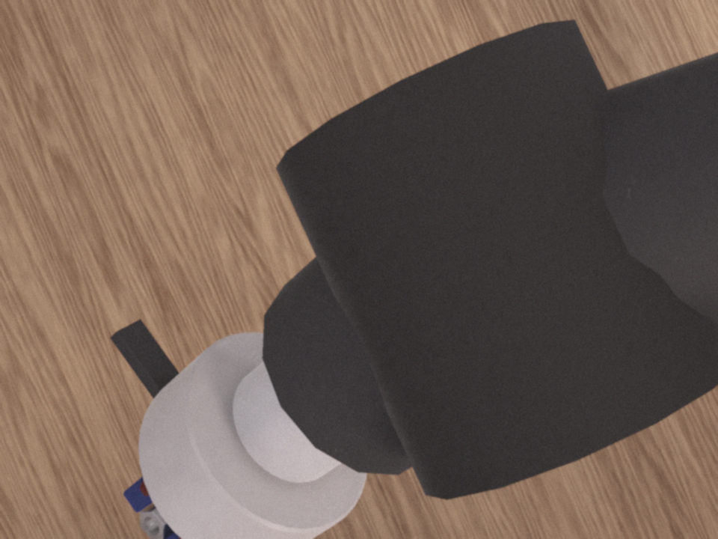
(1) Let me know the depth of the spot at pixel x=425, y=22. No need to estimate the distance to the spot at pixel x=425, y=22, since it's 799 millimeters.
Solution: Based on your figure, 799 millimeters.
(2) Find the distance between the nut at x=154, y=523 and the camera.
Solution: Depth: 449 millimeters.
